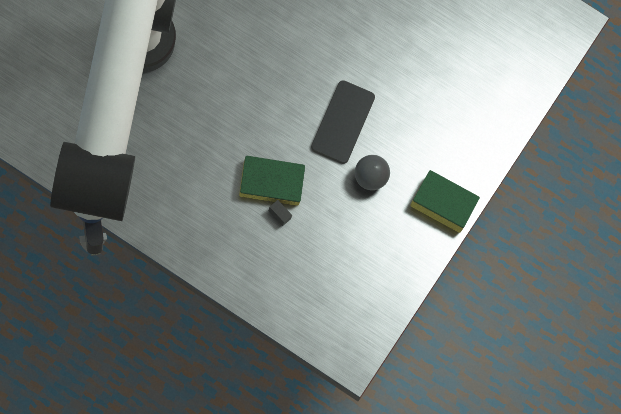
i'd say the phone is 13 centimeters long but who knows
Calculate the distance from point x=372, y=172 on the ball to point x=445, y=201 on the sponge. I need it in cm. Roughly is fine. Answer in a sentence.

The vector from point x=372, y=172 on the ball to point x=445, y=201 on the sponge has a length of 15 centimeters.

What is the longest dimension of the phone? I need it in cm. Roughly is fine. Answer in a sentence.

The longest visible dimension of the phone is 16 centimeters.

